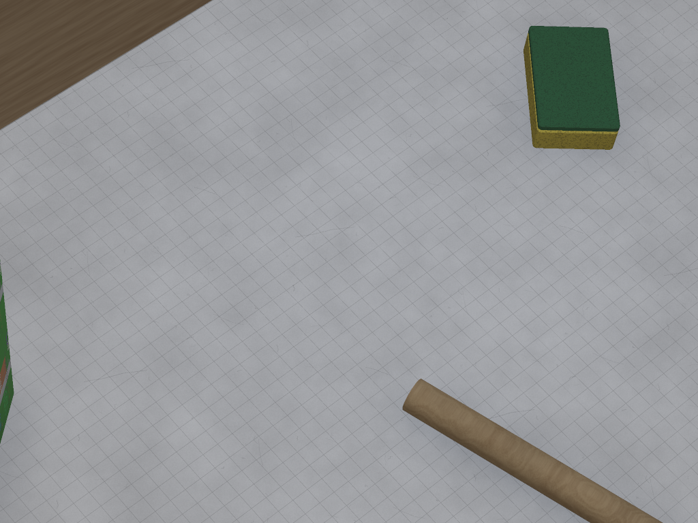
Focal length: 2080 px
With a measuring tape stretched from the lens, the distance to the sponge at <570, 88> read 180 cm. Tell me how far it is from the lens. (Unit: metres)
1.8 m
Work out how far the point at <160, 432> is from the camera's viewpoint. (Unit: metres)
1.63 m
